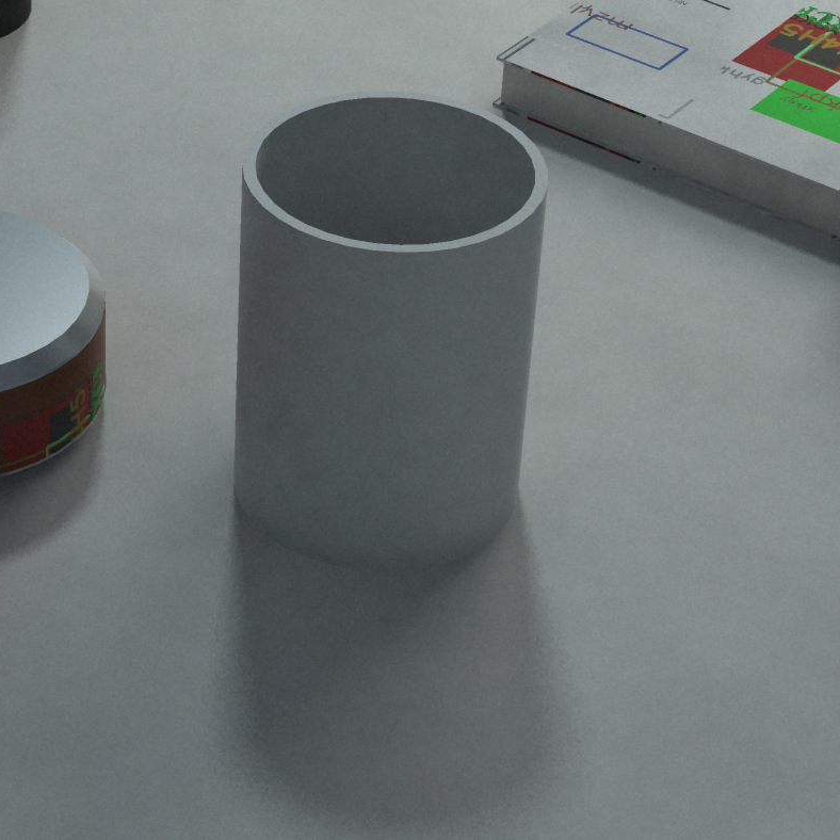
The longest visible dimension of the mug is 11.6 cm.
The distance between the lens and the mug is 69.6 cm.
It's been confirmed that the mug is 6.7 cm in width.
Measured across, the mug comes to 6.7 cm.
